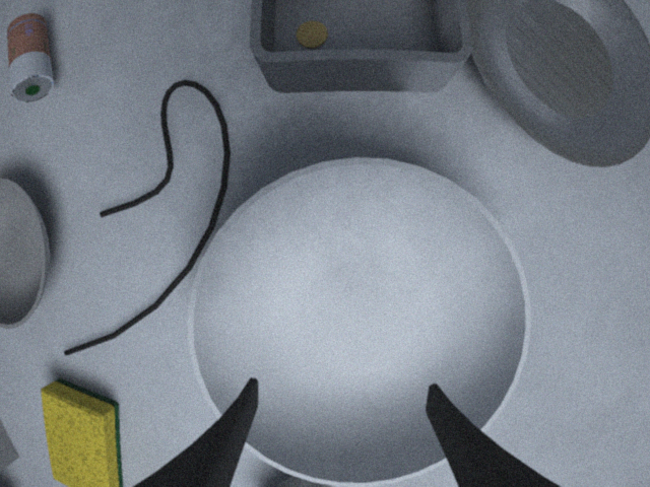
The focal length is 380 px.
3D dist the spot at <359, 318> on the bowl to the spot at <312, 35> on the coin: 6.5 inches
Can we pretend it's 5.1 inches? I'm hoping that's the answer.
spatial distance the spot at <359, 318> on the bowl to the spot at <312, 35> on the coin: 6.5 inches
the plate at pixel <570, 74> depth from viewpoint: 7.7 inches
